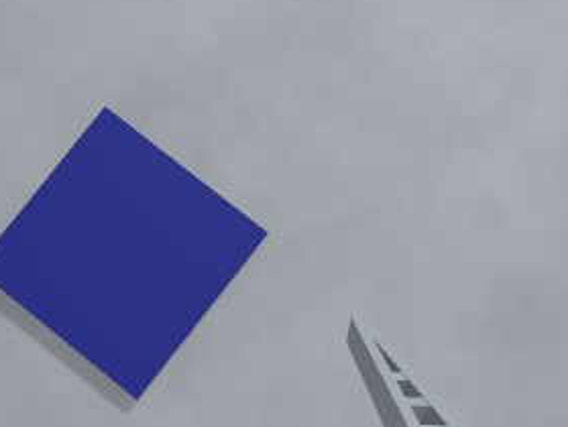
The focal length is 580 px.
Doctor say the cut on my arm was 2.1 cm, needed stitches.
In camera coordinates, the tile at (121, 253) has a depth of 22.2 cm.
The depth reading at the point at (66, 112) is 23.1 cm.
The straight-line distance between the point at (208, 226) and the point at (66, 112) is 7.7 cm.
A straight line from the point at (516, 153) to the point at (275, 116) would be 9.8 cm long.
